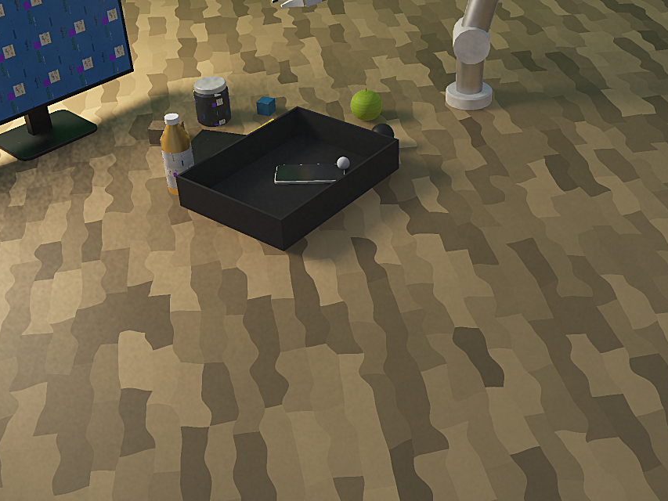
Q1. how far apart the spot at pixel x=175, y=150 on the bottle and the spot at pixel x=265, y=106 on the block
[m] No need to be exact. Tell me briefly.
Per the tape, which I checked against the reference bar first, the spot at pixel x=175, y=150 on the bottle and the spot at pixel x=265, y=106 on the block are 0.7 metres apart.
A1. I get 0.7 metres.

